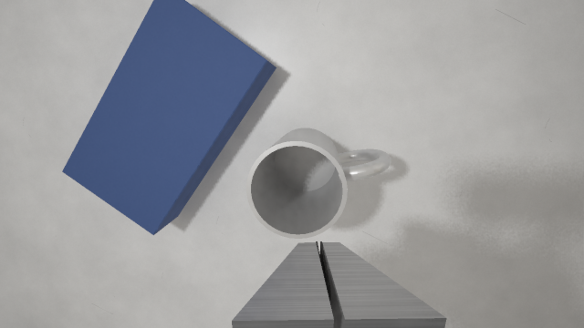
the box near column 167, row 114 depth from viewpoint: 25.3 centimeters
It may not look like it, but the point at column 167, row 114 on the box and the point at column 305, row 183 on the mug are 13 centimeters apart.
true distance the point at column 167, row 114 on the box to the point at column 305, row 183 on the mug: 13 centimeters
